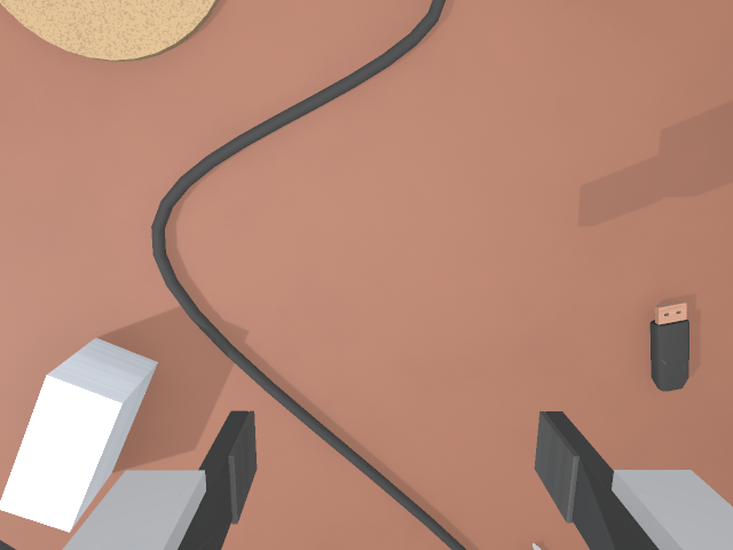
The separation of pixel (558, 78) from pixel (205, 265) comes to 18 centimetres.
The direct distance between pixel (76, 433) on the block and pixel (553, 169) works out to 24 centimetres.
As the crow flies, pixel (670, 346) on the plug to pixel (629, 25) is 15 centimetres.
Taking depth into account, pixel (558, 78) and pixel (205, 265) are 18 centimetres apart.
